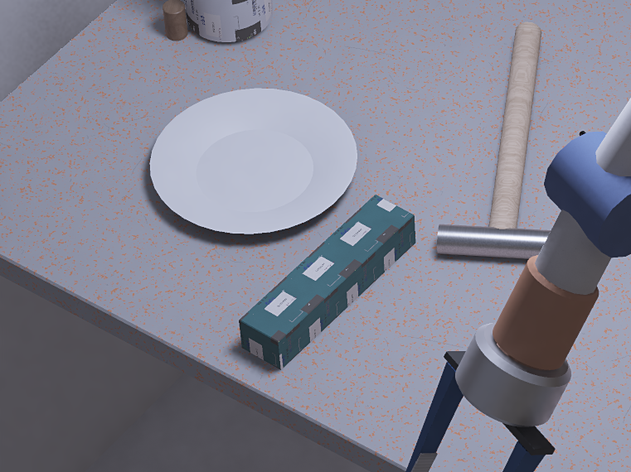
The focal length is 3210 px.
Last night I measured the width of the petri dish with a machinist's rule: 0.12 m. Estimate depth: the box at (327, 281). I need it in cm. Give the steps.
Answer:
Real size: about 5.5 cm
Endpoints: (306, 257), (349, 304)
Apparent size = sqrt((349 - 306)^2 + (304 - 257)^2) = 64 px
Distance = focal length * real size / apparent size = 3210 * 5.5 / 64 = 275.9 cm
